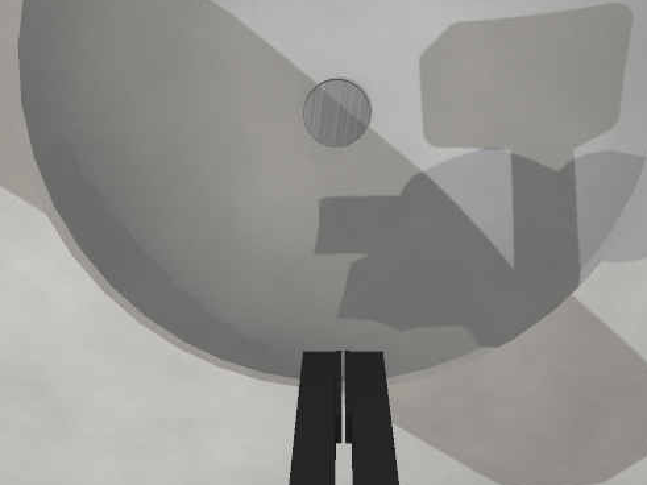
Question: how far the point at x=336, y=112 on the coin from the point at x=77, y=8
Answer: 2.8 in

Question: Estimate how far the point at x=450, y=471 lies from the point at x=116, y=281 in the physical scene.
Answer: 7 in

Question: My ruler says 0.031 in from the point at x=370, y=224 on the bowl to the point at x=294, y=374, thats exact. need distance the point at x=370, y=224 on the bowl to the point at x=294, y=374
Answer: About 2.2 in, going by the photo. Is 0.031 in a typo?

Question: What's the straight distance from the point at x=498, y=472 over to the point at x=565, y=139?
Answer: 6.6 in

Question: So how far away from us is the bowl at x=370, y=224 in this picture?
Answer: 6.3 in

